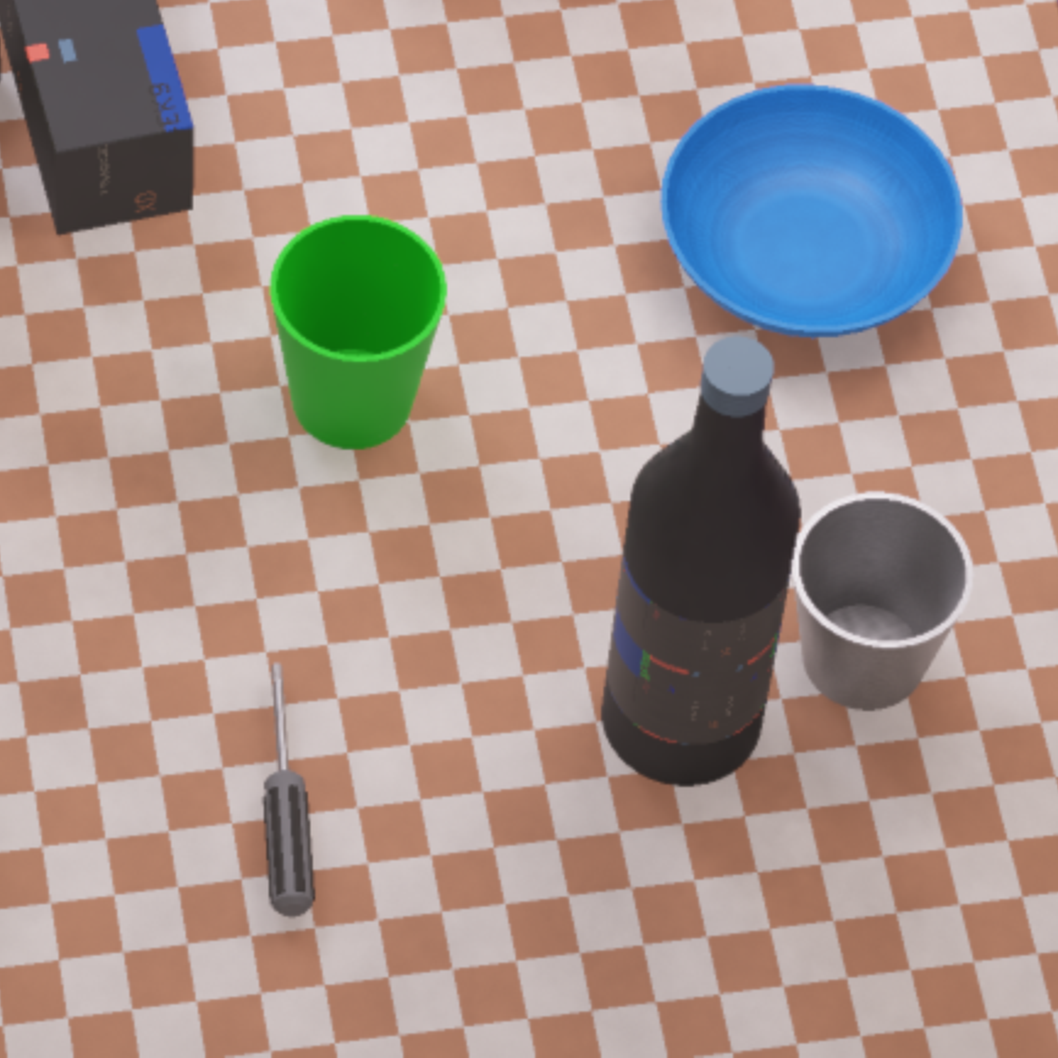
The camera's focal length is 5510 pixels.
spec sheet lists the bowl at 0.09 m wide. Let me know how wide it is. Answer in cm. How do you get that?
Real size ~ 9.0 cm, as given
There's nothing to calculate: the width is 9.0 cm.
